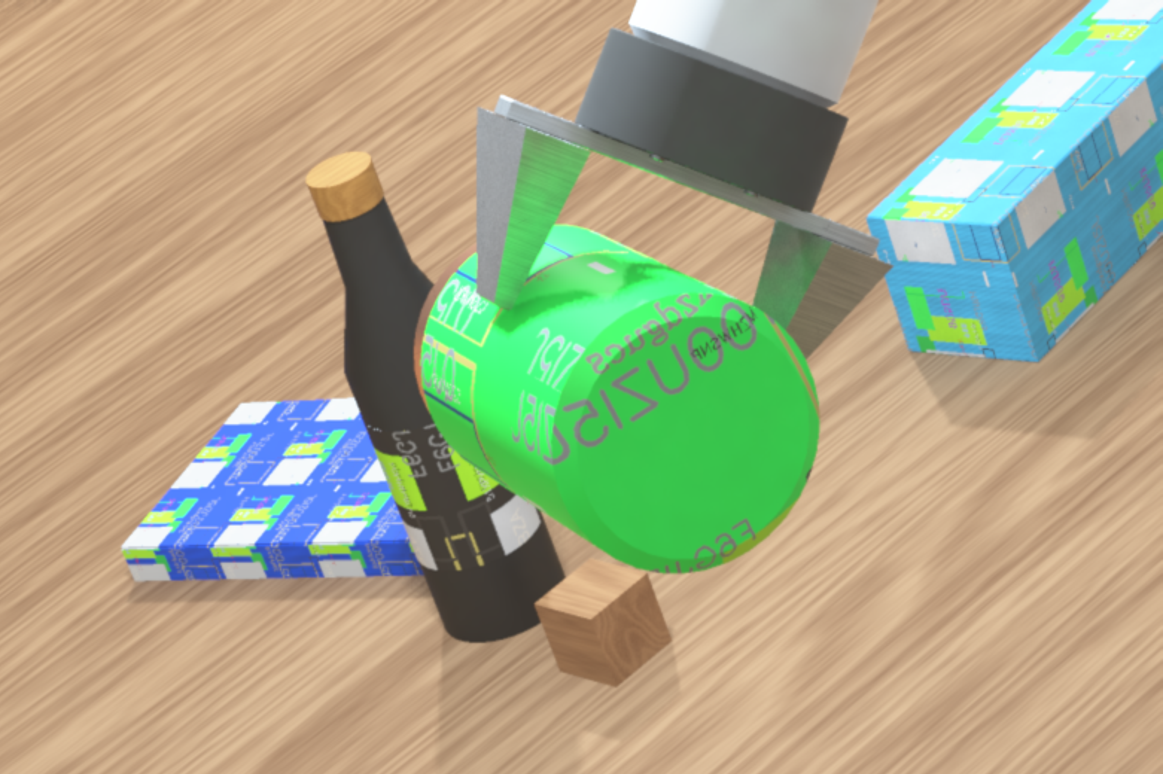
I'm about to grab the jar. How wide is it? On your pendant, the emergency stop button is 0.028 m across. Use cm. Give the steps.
Depth ≈ 140.1 cm
Edge pixels: (552, 519), (676, 271)
Size in the image = √((676 − 552)² + (519 − 271)²) = 277 px
Focal length ≈ 4630 px
Physical size = depth × size in the image ÷ focal length = 140.1 × 277 ÷ 4630 = 8.4 cm
